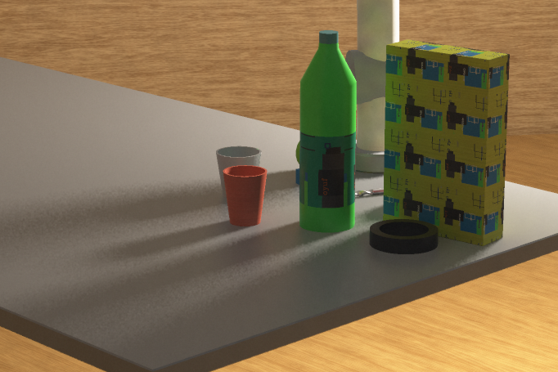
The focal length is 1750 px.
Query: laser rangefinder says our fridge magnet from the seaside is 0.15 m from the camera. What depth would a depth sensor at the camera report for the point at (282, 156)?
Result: 3.19 m
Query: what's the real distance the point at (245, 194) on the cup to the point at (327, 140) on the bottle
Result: 0.16 m
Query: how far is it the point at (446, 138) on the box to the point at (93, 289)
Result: 0.6 m
